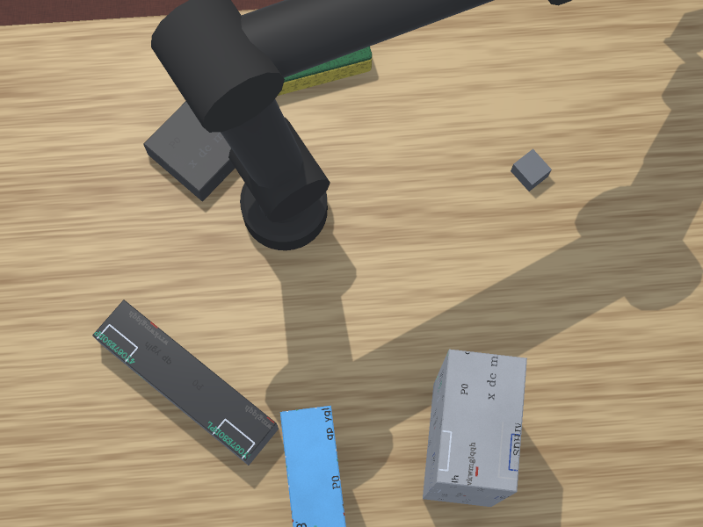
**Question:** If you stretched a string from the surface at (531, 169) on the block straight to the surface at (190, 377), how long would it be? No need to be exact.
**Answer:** 14 inches

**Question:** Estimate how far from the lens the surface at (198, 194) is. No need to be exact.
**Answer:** 42 inches

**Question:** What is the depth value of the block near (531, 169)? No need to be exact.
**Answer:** 42 inches

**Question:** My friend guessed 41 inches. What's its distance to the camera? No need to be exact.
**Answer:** 42 inches

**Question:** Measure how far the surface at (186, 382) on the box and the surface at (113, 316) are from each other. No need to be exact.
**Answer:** 3 inches

